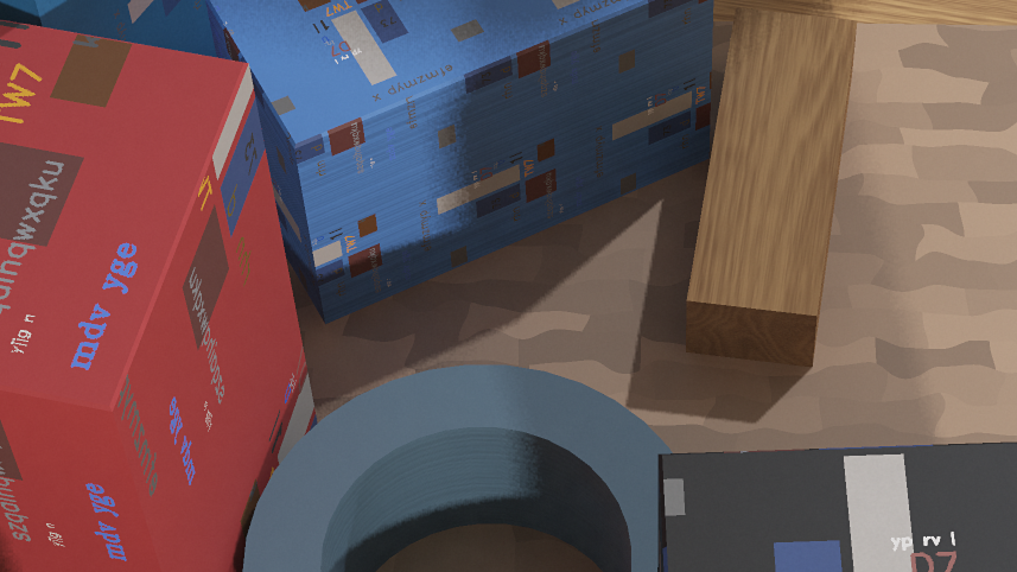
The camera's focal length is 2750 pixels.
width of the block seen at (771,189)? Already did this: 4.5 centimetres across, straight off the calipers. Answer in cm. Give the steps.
True size ≈ 4.5 cm, as given
Answer: 4.5 cm
